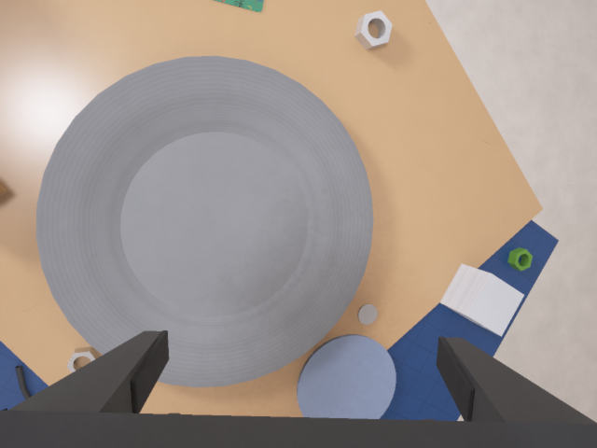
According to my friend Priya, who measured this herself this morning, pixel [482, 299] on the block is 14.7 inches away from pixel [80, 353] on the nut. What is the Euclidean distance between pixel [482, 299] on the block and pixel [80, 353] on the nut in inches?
14.7 inches
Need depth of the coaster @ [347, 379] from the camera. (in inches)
19.1 inches
